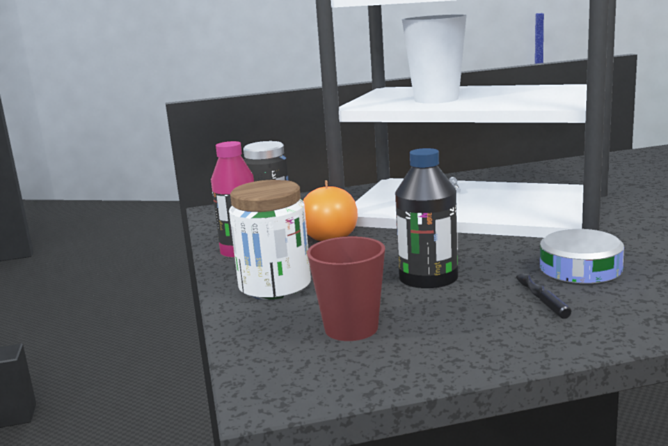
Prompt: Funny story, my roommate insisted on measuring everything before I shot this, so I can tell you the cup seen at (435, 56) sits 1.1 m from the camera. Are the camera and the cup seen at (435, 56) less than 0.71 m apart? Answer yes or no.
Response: no

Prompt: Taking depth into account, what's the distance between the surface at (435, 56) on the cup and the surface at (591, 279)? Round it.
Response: 0.41 m

